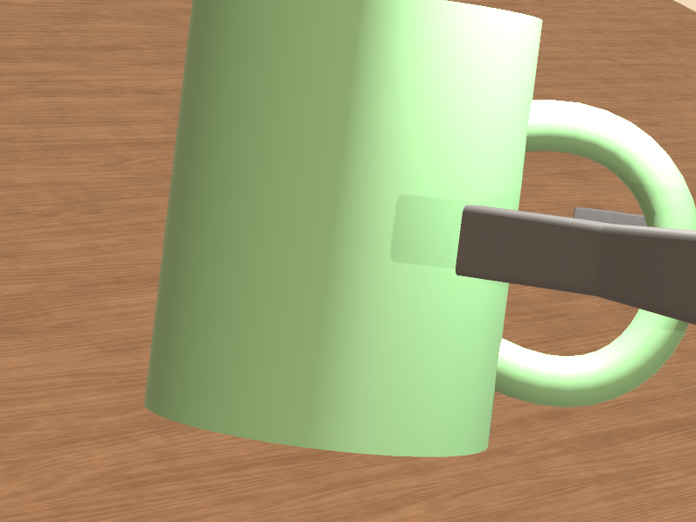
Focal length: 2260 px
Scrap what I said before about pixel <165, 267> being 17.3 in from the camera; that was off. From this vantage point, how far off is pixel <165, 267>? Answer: 17 in
